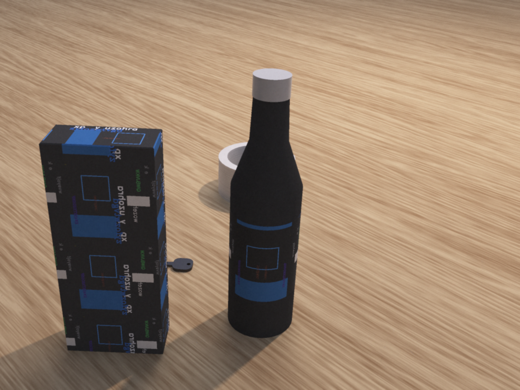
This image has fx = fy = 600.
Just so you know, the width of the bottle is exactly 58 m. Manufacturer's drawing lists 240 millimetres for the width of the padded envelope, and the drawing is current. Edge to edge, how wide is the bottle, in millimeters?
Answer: 58 m can't be right. It looks like about 58 millimetres.
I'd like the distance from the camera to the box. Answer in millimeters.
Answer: 456 millimetres.
